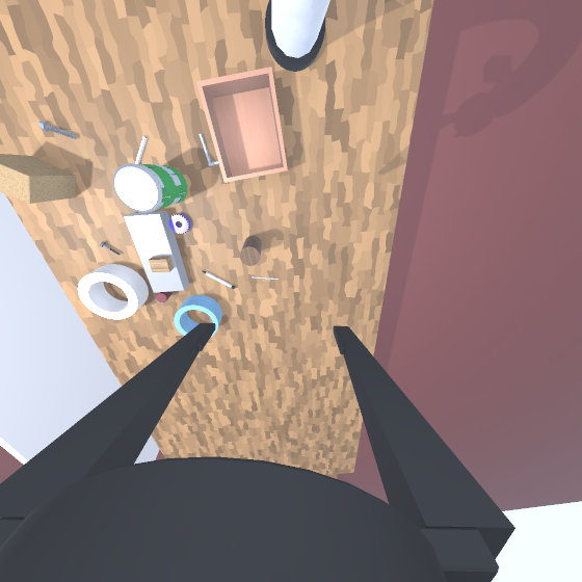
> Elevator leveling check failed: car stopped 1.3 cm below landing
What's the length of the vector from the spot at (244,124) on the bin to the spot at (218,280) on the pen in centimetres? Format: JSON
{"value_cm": 31.1}
